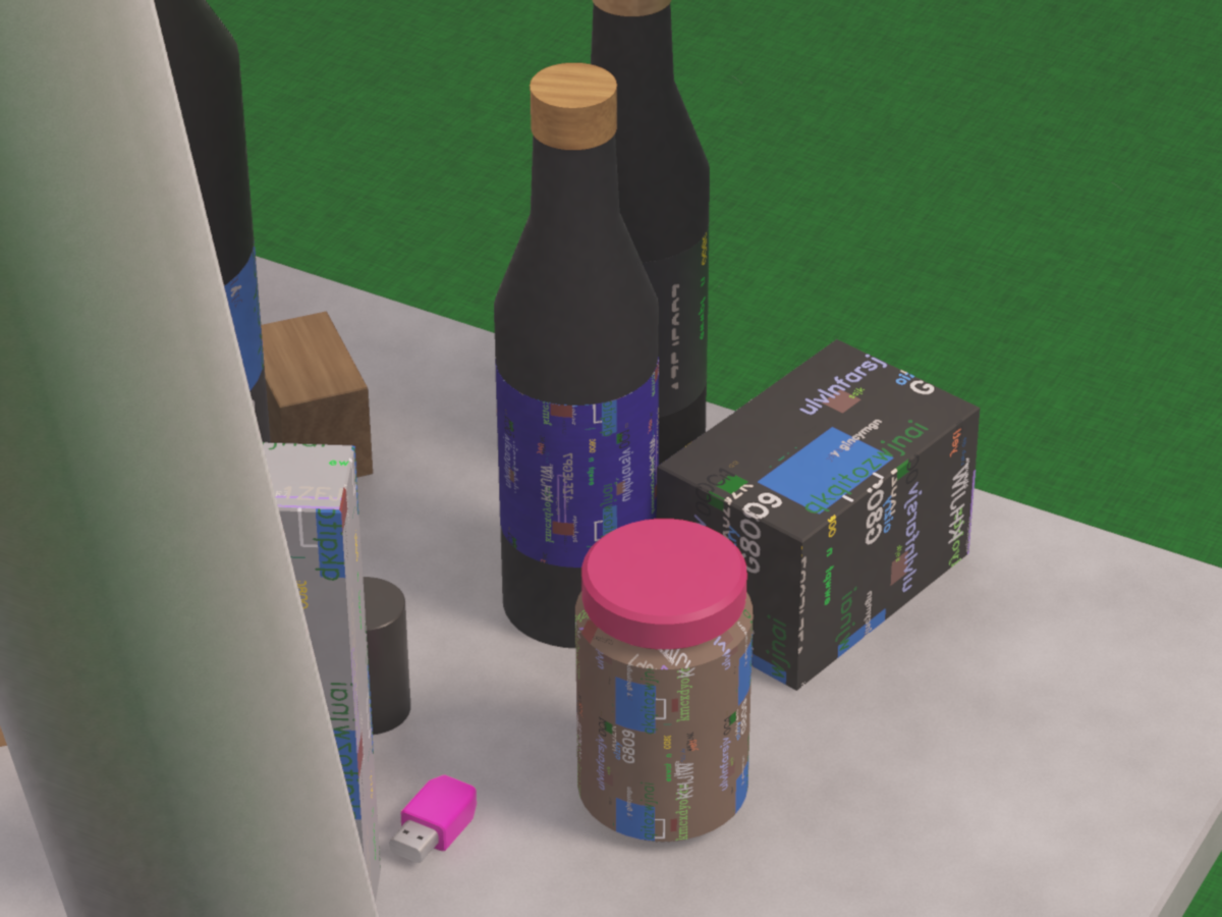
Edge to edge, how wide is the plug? around 0.021 m
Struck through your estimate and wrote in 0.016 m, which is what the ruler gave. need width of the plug 0.016 m
